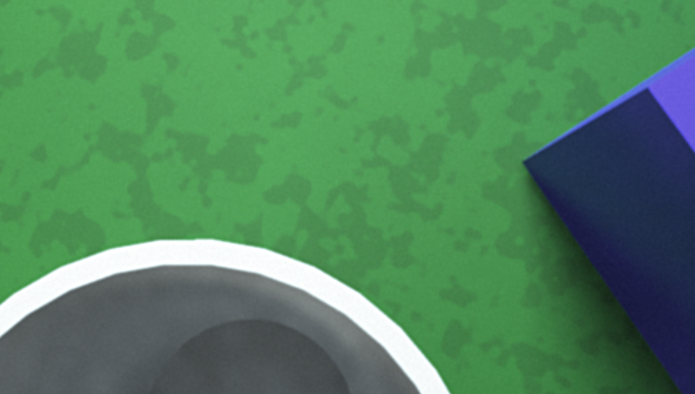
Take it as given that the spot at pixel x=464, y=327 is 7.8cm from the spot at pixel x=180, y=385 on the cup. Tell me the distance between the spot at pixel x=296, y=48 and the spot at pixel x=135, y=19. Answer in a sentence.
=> Between the spot at pixel x=296, y=48 and the spot at pixel x=135, y=19, the distance is 4.8cm.
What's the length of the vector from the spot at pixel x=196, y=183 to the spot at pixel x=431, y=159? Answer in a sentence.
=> As the crow flies, the spot at pixel x=196, y=183 to the spot at pixel x=431, y=159 is 6.7cm.
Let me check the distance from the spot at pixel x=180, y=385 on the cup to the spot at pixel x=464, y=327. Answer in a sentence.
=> A string stretched from the spot at pixel x=180, y=385 on the cup to the spot at pixel x=464, y=327 would measure 7.8cm.
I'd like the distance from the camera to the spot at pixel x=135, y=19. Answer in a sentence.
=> Measured from the camera, the spot at pixel x=135, y=19 is 21.8cm away.
